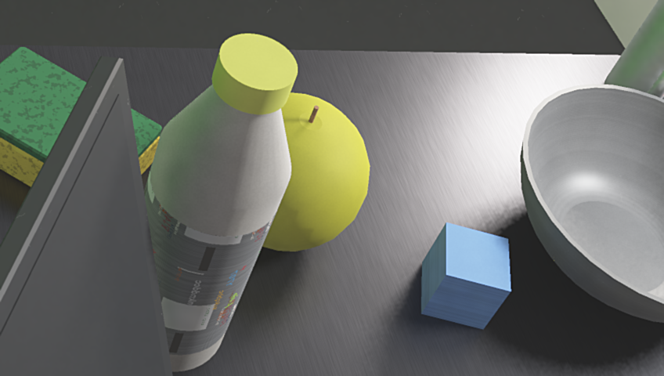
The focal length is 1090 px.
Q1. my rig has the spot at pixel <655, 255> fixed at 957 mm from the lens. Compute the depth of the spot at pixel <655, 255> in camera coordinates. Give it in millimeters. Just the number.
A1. 957

